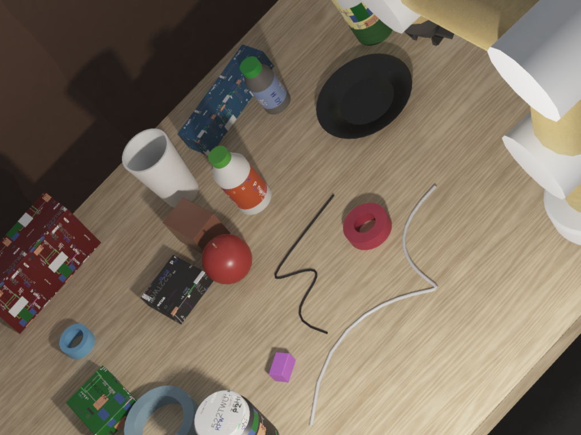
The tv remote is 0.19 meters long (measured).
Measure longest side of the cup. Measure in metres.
0.12
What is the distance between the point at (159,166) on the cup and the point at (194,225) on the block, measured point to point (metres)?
0.1
